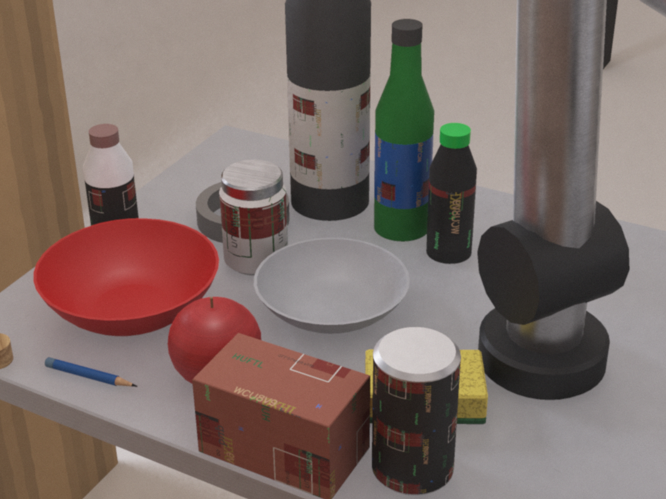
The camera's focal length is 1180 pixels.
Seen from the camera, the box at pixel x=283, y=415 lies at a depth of 0.905 m.
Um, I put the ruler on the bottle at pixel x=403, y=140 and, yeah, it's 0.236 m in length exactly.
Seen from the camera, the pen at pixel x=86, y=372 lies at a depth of 1.064 m.
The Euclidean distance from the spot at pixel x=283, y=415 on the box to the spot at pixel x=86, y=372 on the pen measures 0.238 m.
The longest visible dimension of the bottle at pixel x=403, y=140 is 0.236 m.
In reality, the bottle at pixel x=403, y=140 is 0.058 m wide.
